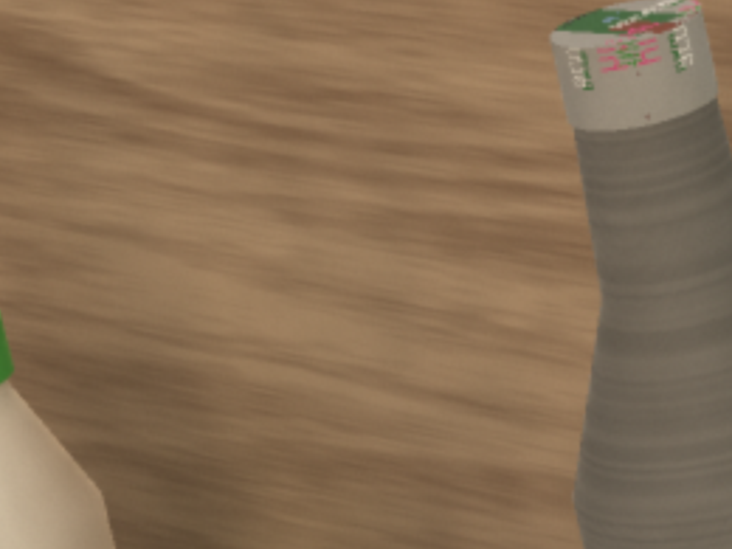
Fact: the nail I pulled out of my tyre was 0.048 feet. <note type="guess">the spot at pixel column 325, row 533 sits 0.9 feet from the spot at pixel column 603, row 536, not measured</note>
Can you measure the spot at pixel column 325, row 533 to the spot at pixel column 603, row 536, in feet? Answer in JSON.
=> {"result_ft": 0.8}
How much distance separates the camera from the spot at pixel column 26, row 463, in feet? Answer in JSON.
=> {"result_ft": 5.1}
